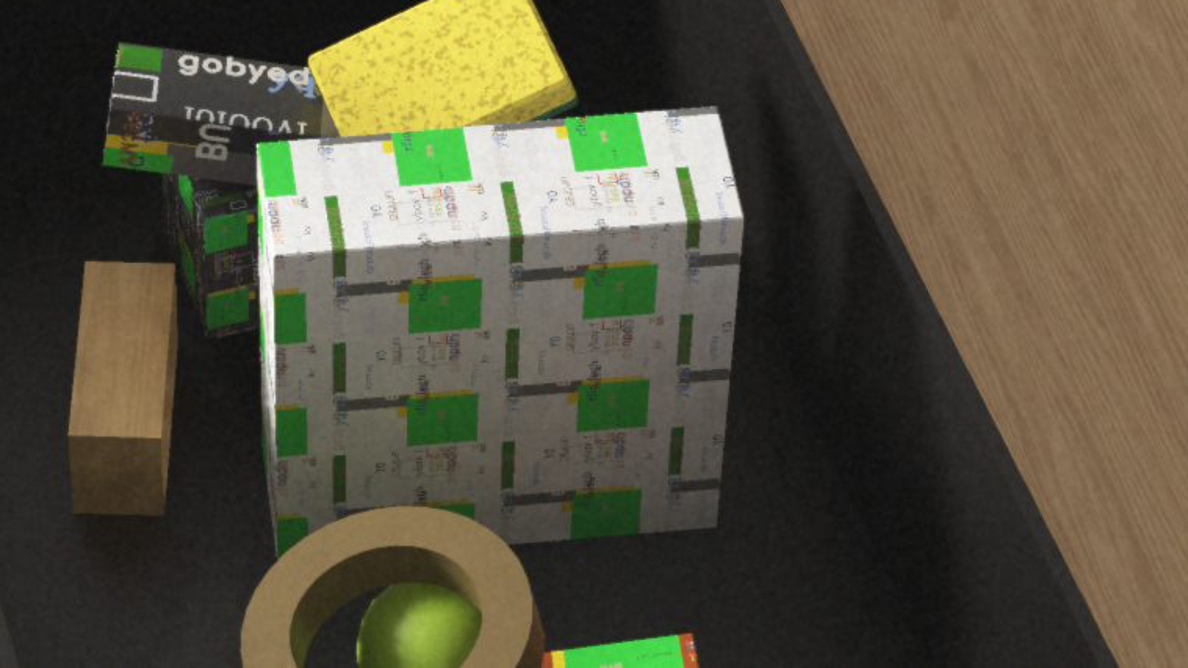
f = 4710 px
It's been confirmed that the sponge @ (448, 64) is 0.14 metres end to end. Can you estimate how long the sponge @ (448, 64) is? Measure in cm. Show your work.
Real size ≈ 14.0 cm, as given
Answer: 14.0 cm
